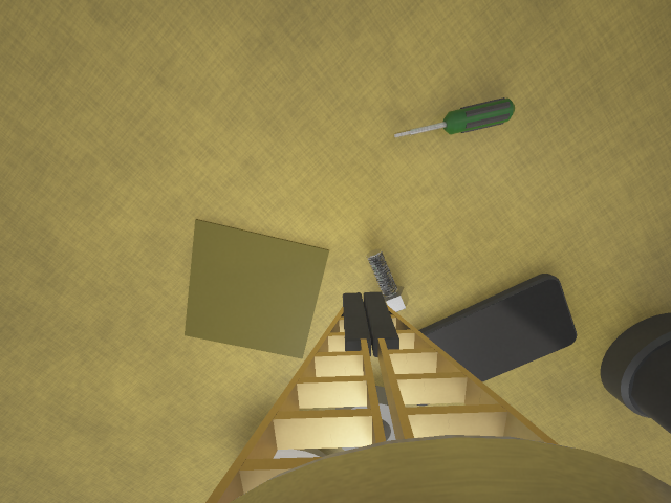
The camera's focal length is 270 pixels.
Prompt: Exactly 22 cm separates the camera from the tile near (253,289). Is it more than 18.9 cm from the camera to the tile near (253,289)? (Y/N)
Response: Y.

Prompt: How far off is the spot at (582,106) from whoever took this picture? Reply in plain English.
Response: 18.4 cm from the camera.

